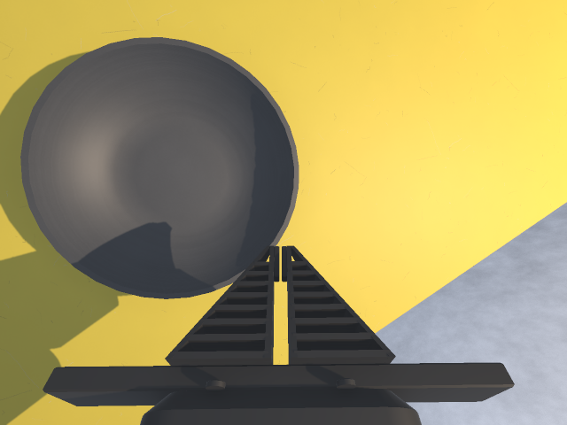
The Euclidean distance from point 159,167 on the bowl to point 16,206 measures 8 centimetres.
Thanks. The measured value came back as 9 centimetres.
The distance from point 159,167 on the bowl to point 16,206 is 9 centimetres.
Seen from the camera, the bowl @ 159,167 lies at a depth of 18.2 centimetres.
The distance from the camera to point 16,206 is 16.9 centimetres.
